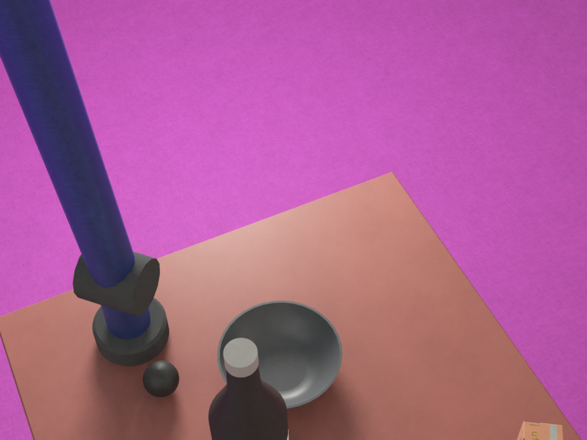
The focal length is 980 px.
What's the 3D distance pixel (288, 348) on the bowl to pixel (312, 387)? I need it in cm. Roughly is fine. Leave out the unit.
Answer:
6
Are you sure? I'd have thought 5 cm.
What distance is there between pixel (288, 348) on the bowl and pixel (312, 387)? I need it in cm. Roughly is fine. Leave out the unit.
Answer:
6
